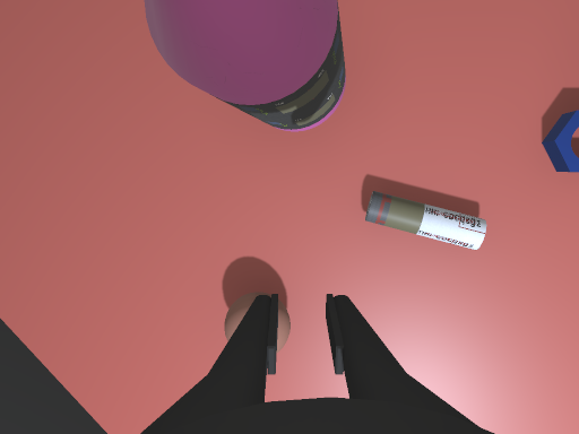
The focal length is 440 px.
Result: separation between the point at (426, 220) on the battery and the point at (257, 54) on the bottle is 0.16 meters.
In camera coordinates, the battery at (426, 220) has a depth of 0.251 meters.
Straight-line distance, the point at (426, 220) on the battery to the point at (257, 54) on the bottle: 0.16 meters.
